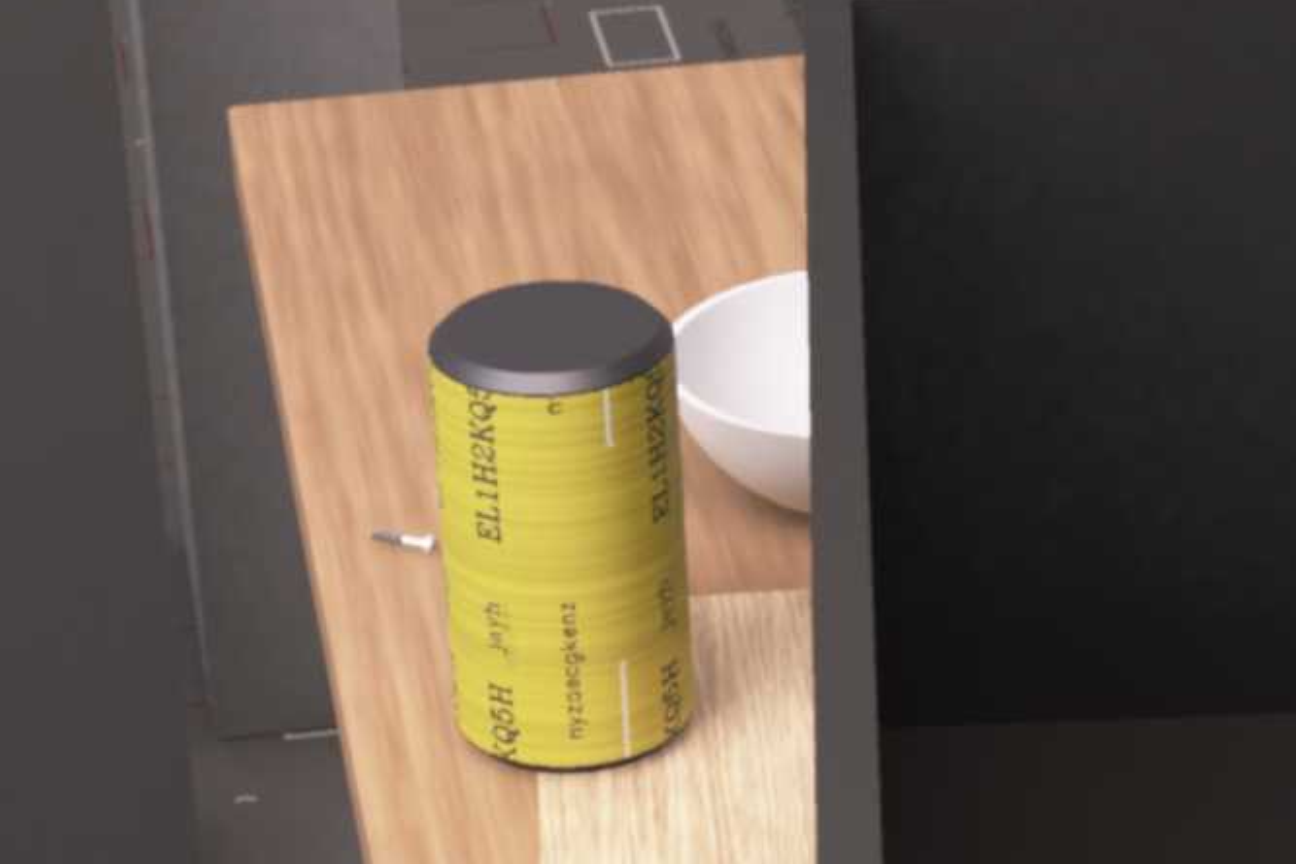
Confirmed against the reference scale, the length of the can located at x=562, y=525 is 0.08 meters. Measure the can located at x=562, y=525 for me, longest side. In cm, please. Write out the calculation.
Actual span = 8.0 cm (your figure)
So the length is 8.0 cm.
